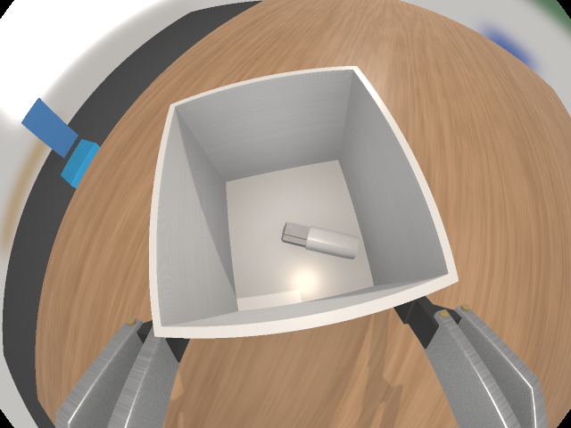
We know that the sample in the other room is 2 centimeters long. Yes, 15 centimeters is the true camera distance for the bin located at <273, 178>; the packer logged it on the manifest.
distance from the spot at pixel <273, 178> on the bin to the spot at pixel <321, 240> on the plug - 6 centimeters
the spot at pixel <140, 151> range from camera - 18 centimeters
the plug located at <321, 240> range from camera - 12 centimeters
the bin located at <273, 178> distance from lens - 15 centimeters
